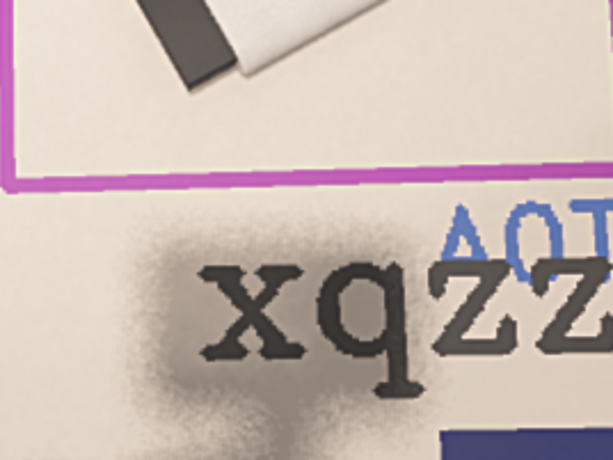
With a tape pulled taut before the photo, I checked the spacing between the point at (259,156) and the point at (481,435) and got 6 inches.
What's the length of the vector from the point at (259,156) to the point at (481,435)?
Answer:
6 inches
